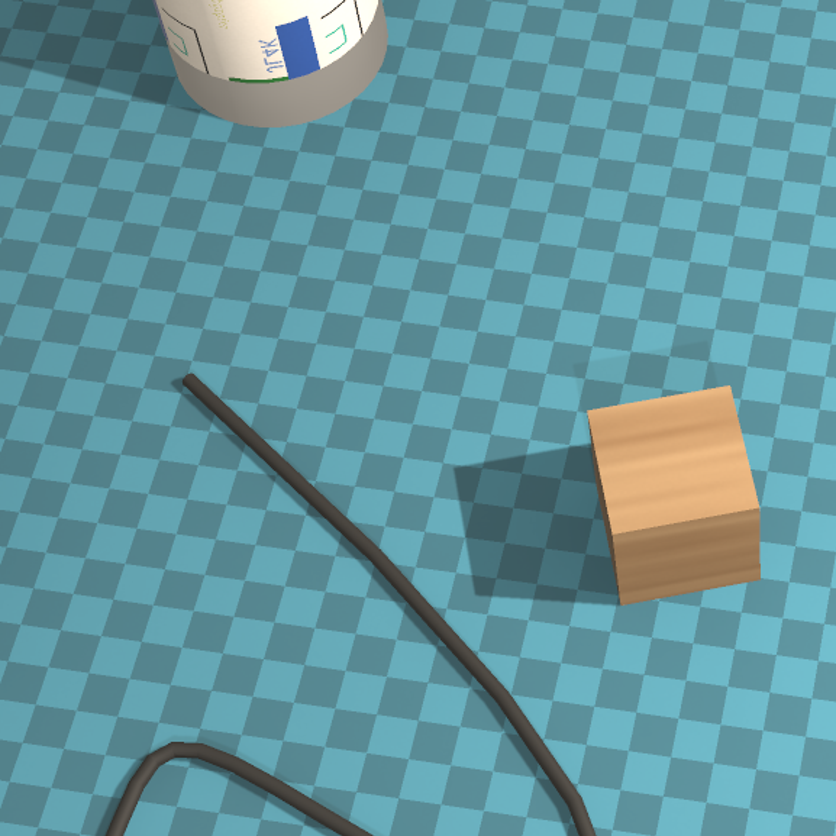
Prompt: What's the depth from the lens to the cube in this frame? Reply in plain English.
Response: The depth of the cube is 457 mm.

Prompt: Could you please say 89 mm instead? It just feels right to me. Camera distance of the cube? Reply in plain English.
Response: The cube is at a depth of 457 mm.

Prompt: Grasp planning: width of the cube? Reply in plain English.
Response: For the cube, the width is 29 mm.

